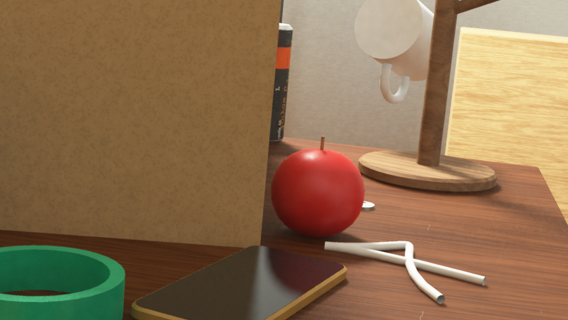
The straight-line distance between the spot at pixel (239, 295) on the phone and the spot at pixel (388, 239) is 20.4cm.
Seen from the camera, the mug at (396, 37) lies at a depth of 99.1cm.
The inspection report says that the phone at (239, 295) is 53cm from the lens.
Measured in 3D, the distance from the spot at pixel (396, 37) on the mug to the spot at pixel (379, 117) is 342.7cm.
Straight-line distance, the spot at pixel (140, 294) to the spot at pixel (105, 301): 6.8cm.
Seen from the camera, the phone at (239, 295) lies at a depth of 53cm.
